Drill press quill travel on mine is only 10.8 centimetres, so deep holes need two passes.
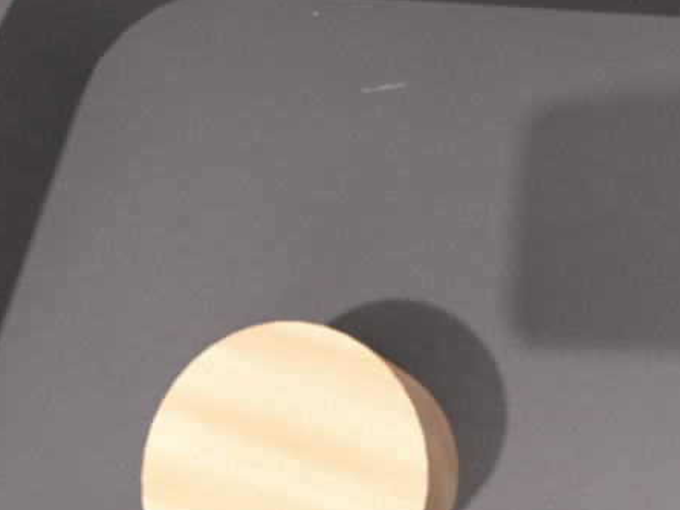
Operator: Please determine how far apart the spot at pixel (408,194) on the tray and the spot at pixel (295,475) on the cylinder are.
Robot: They're about 5.3 centimetres apart.
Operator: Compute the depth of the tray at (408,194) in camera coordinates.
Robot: Depth: 11.4 centimetres.
